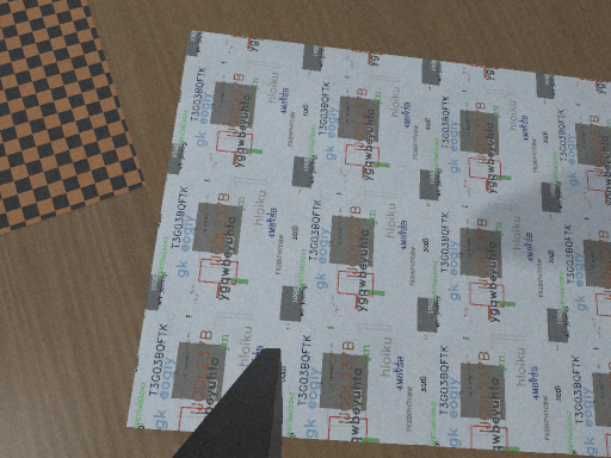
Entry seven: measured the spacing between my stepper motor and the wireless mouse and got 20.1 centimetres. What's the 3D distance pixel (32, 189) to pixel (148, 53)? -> About 91.5 centimetres apart.
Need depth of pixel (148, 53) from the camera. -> Roughly 21.9 centimetres from the viewpoint.
